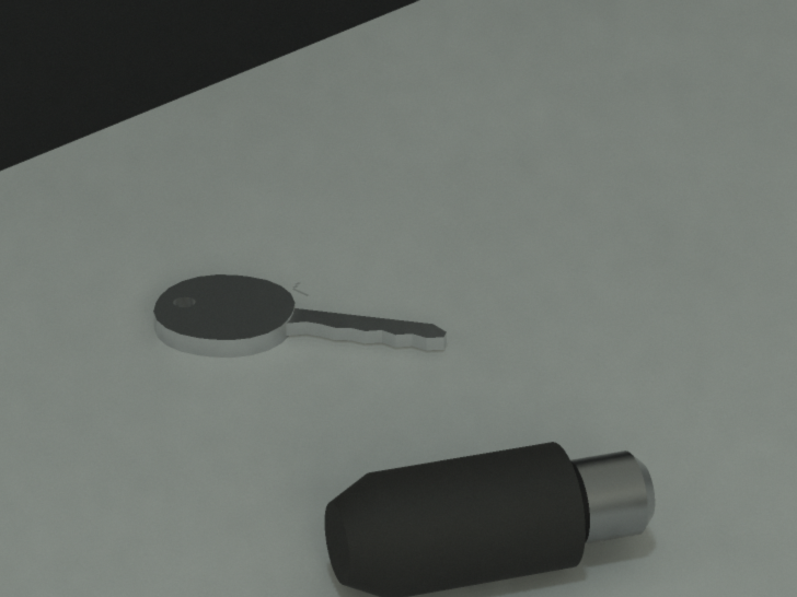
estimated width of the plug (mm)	20
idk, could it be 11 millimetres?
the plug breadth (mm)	20
